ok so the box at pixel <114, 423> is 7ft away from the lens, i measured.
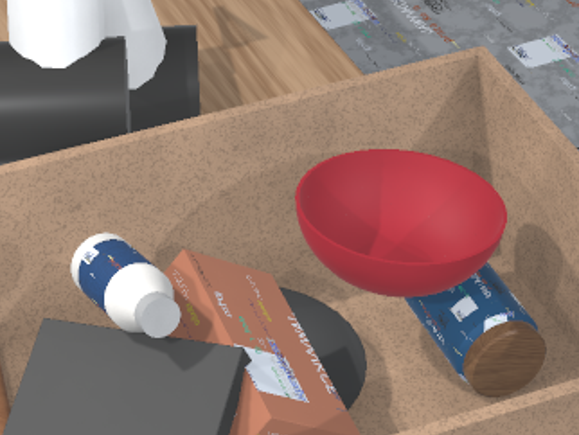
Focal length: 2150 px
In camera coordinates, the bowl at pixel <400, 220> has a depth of 8ft.
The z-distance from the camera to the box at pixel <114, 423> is 7ft.
